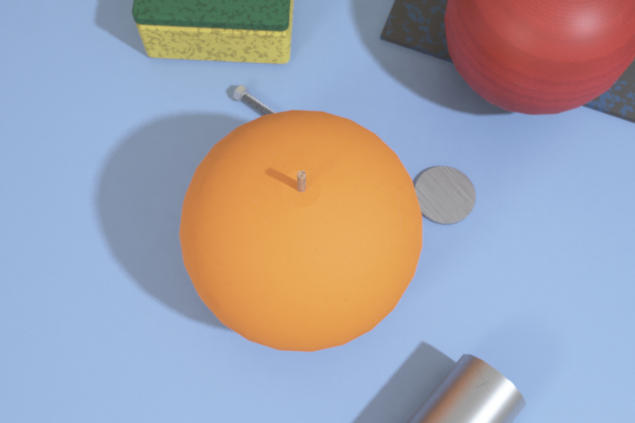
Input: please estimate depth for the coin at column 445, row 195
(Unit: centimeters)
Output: 28
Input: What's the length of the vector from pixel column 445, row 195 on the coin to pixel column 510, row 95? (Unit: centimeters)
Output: 5
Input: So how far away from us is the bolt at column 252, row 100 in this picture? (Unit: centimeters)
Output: 29
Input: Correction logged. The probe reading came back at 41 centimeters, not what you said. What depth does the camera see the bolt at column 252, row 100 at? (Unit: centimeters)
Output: 41
